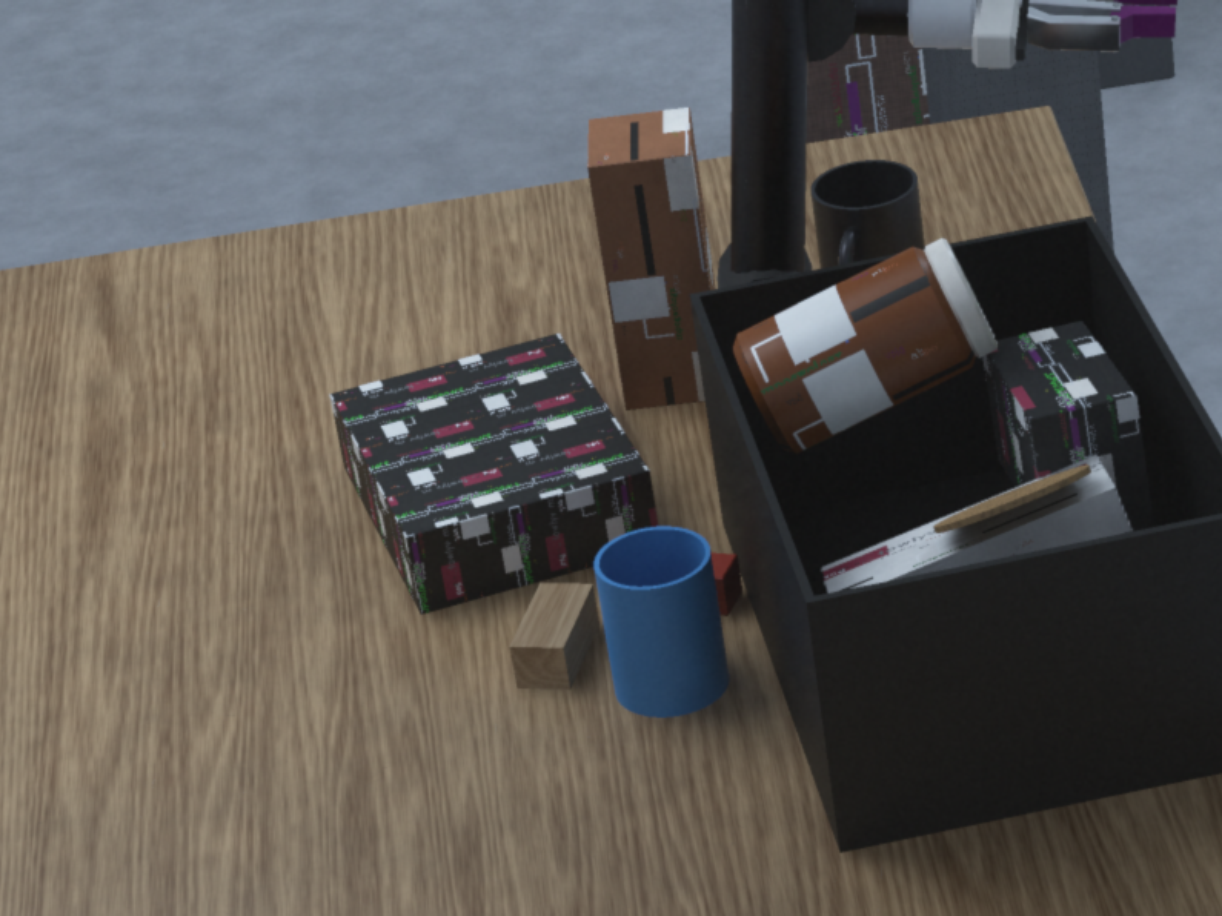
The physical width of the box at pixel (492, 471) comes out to 17 centimetres.
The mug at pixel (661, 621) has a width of 7 centimetres.
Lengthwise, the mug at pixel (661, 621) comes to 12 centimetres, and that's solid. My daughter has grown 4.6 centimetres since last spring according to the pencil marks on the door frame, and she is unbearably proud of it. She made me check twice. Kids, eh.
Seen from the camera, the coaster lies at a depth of 244 centimetres.
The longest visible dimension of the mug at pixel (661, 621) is 12 centimetres.
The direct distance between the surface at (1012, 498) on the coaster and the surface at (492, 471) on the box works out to 45 centimetres.
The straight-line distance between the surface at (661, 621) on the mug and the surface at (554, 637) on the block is 10 centimetres.
